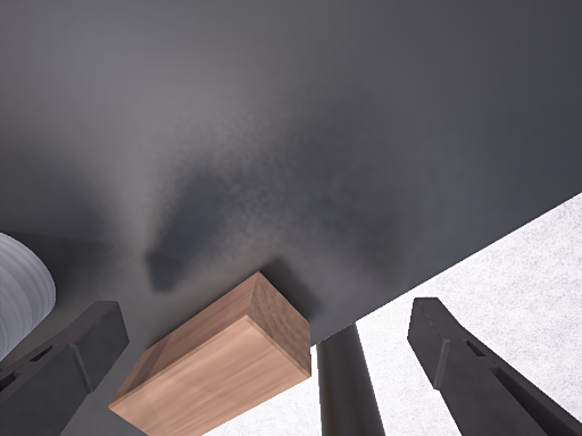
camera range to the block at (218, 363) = 9.4 cm
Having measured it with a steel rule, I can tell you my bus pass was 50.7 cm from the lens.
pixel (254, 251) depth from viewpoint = 11 cm
